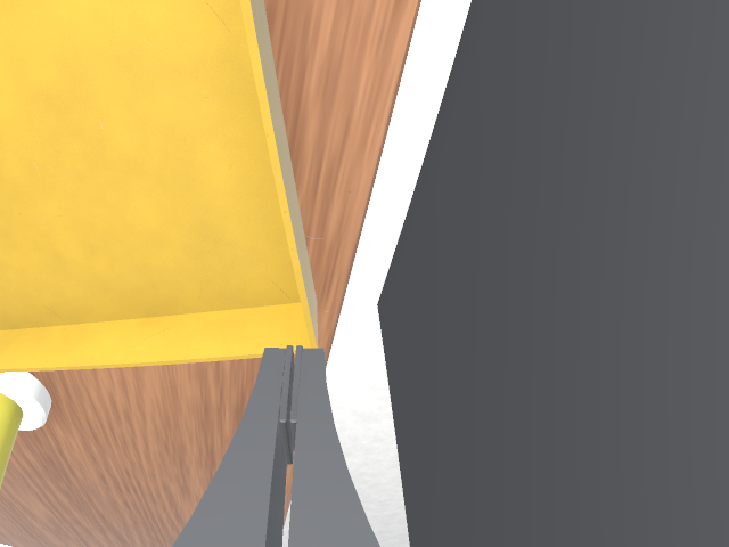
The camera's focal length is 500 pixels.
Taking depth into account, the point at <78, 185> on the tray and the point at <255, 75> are 0.131m apart.
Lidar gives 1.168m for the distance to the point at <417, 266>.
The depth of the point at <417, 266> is 1.168m.
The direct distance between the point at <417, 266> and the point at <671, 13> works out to 0.839m.
